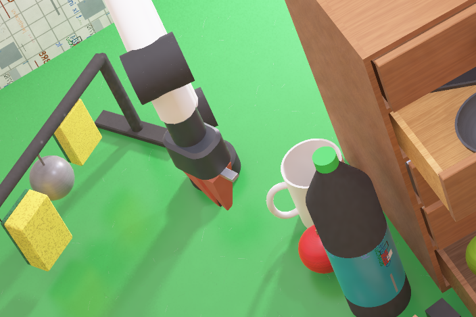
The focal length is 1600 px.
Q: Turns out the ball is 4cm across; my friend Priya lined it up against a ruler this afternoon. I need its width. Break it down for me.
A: True span = 4.0 cm, as given
There's nothing to calculate: the width is 4.0 cm.
